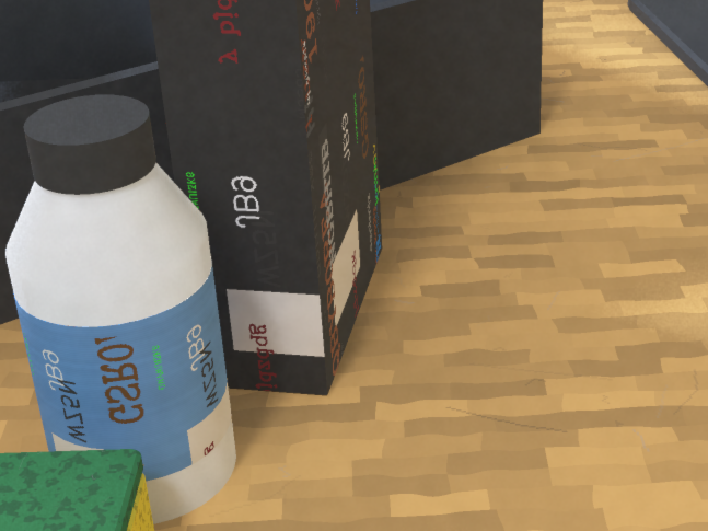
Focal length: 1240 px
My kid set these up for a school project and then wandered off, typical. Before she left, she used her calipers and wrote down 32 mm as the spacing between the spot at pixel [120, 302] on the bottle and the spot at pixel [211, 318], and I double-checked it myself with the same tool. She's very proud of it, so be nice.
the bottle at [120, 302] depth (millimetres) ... 305
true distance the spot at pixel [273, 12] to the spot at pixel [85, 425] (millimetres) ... 118
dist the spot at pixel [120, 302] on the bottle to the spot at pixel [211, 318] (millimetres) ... 32
